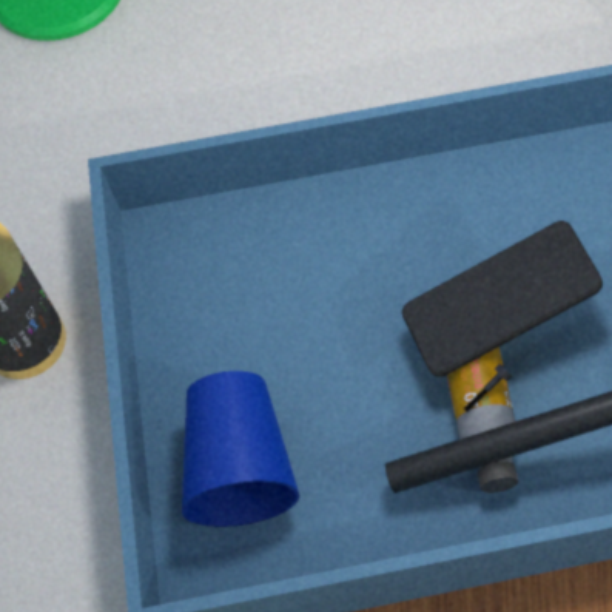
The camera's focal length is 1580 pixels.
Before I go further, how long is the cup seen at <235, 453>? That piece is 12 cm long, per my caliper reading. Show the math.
Actual size ≈ 12.0 cm (as stated)
There's nothing to calculate: the length is 12.0 cm.
